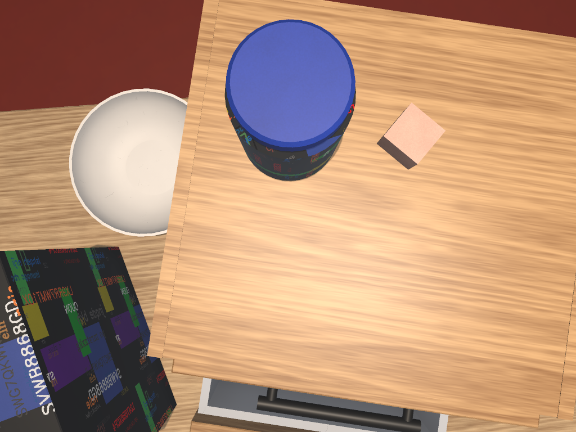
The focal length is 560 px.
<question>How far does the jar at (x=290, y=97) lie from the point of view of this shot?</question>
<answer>24.2 cm</answer>
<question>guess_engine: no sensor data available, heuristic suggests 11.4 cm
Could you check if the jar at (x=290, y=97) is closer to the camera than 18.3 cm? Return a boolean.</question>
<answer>False</answer>
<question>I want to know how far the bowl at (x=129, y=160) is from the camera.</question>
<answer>67.2 cm</answer>
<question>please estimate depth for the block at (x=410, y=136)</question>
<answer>33.7 cm</answer>
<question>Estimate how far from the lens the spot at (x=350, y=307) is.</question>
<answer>35.9 cm</answer>
